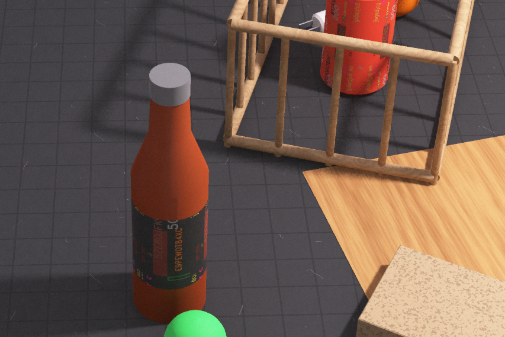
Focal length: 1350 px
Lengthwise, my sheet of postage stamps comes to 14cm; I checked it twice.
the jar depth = 127cm
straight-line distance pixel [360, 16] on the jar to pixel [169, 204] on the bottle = 35cm
